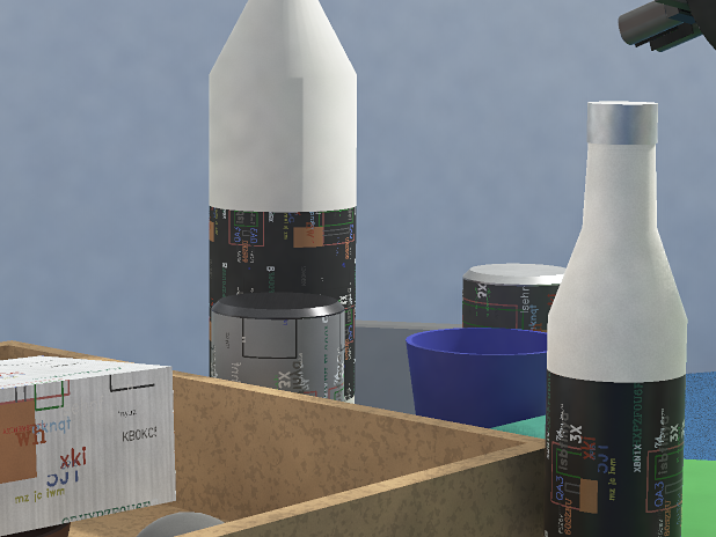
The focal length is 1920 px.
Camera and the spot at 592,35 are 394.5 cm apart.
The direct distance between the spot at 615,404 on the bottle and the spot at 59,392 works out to 19.6 cm.
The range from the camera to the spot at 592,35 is 394.5 cm.
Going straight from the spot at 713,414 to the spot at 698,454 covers 35.1 cm.
